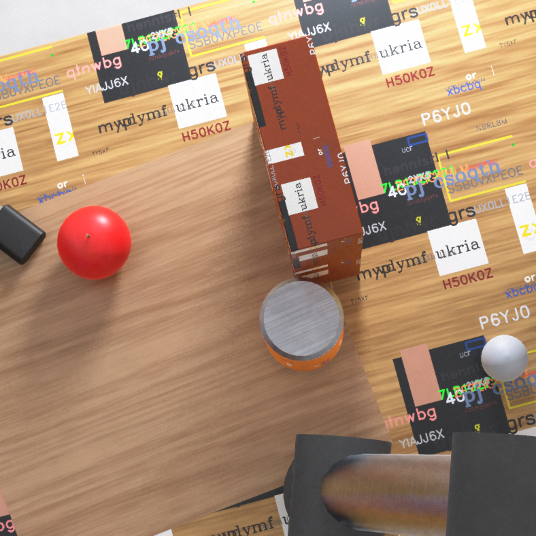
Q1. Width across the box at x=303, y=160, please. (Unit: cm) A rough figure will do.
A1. 6 centimetres

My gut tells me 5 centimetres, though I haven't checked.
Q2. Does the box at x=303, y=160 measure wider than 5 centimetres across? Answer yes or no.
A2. Yes

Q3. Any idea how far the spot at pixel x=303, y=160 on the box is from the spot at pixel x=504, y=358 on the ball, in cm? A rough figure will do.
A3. 29 centimetres

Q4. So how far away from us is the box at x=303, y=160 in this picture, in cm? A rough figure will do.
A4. 128 centimetres

